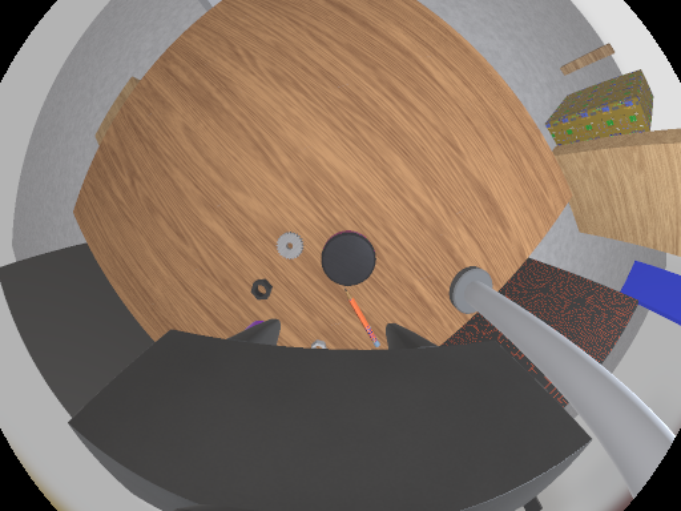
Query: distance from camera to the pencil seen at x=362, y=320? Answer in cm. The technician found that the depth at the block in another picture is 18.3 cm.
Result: 40.7 cm
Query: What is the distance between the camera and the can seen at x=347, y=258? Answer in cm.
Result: 35.9 cm
